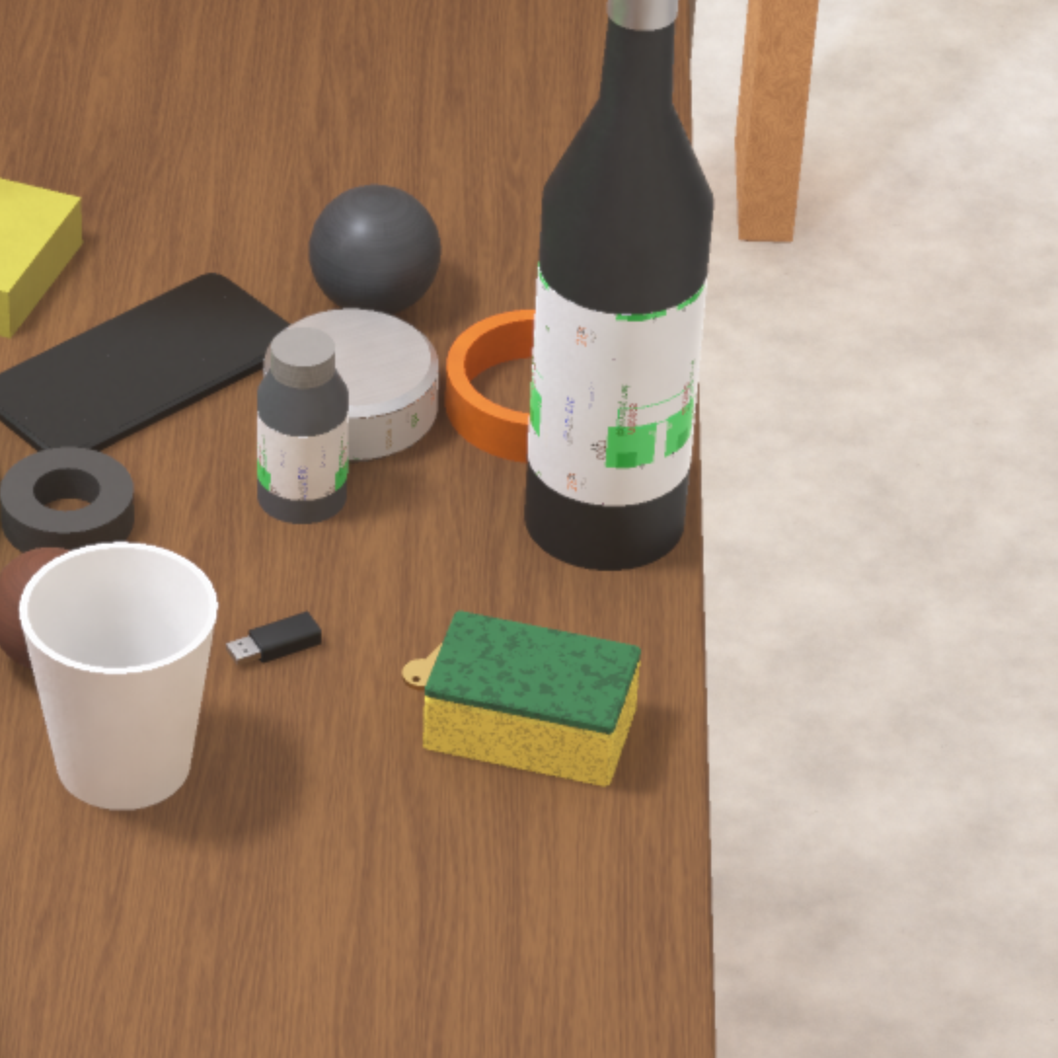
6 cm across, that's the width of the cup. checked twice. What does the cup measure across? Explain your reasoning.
Actual size = 6.0 cm (as stated)
No estimate is needed, so the answer is 6.0 cm.
